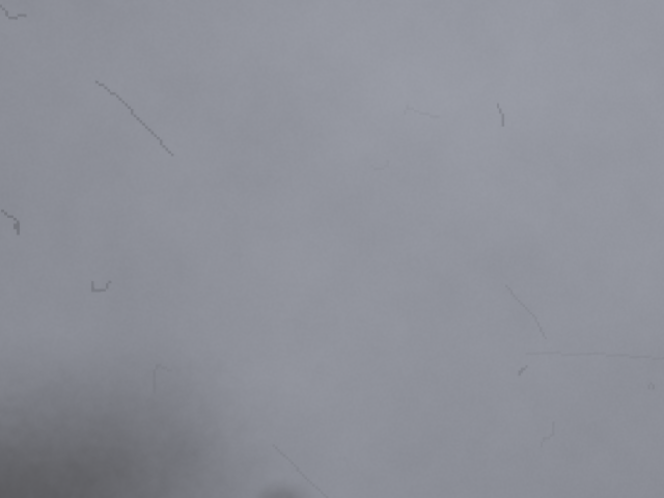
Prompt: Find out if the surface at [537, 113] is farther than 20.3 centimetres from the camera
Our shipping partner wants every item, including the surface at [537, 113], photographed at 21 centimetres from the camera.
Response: No

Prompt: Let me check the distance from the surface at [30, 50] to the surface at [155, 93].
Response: 3 centimetres

